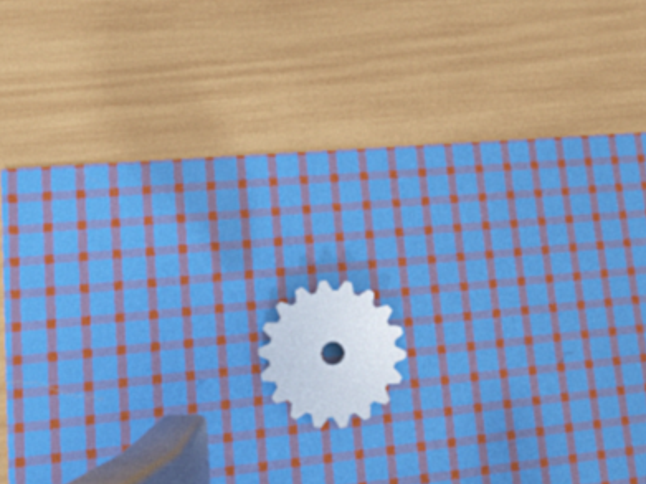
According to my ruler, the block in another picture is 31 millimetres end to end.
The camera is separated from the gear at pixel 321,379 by 180 millimetres.
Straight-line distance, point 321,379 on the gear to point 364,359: 13 millimetres.
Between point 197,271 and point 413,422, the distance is 81 millimetres.
